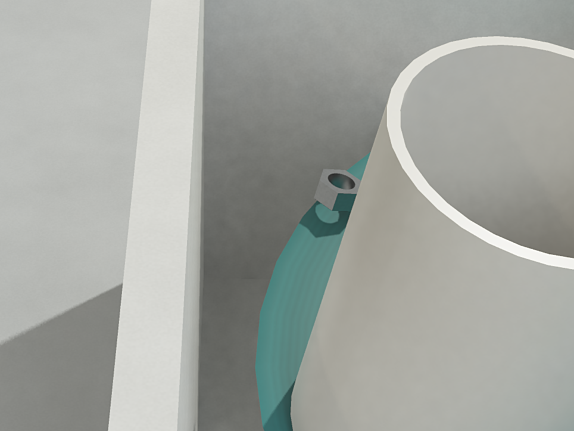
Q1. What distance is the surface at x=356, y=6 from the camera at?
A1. around 48 centimeters

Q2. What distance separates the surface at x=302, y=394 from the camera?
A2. around 37 centimeters

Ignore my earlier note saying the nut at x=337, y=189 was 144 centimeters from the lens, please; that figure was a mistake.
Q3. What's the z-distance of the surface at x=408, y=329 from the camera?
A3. around 32 centimeters

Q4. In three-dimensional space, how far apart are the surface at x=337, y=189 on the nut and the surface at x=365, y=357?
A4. around 11 centimeters

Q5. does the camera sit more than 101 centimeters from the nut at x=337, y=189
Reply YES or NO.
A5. NO

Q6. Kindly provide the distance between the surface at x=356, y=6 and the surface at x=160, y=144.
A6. around 15 centimeters

